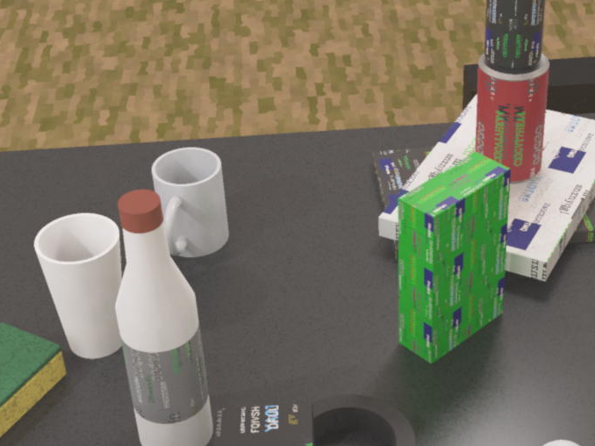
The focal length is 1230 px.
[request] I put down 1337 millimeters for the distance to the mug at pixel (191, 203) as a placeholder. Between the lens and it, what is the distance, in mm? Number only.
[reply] 1157
